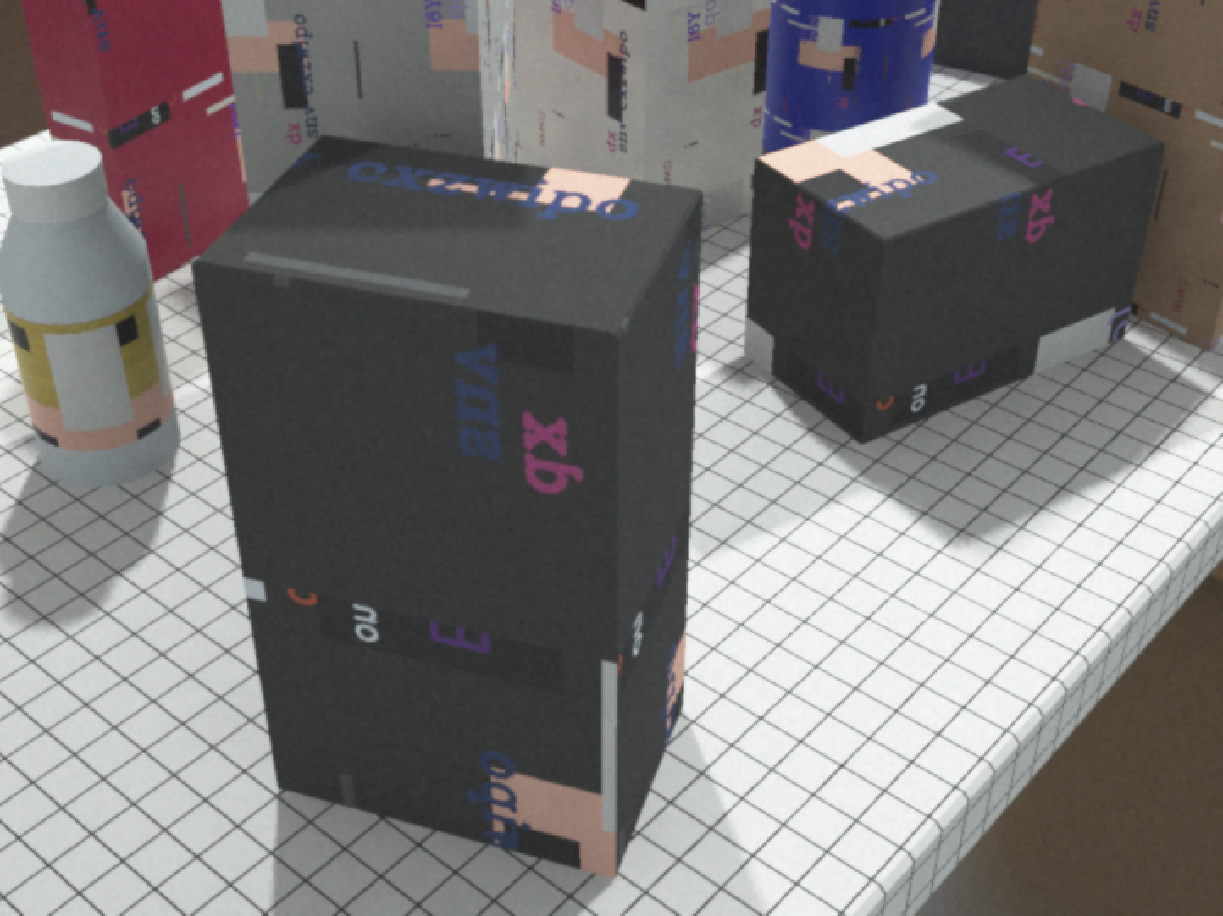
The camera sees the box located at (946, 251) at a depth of 21.2 in.
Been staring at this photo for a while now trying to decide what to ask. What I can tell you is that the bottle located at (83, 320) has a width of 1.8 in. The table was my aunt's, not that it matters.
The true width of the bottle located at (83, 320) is 1.8 in.
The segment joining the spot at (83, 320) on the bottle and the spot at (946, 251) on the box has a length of 10.6 in.
